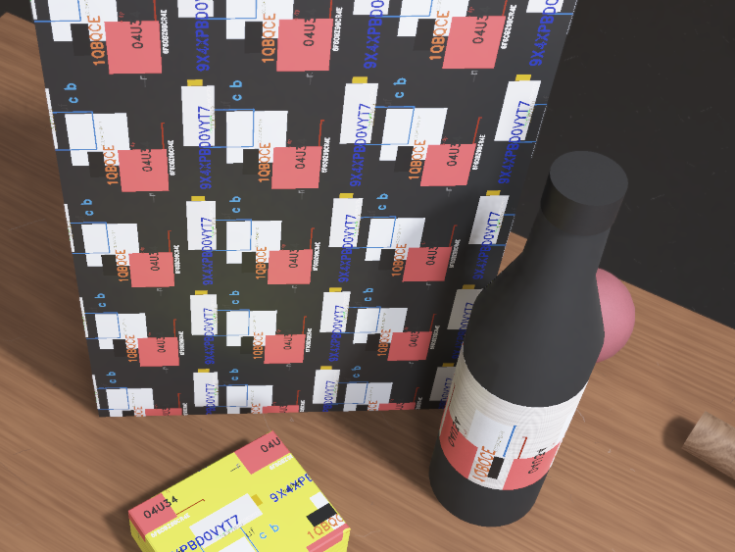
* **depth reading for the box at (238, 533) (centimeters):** 57
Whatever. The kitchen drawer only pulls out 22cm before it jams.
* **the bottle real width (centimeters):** 6
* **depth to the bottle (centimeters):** 49
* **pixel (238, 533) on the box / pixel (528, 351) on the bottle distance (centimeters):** 18
